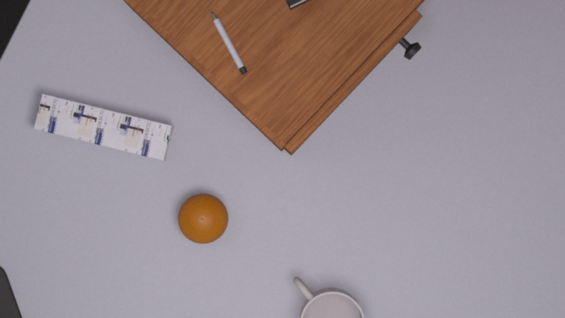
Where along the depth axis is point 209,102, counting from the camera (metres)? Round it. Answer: 2.6 metres.
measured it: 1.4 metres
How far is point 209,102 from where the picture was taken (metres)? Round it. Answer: 1.4 metres.
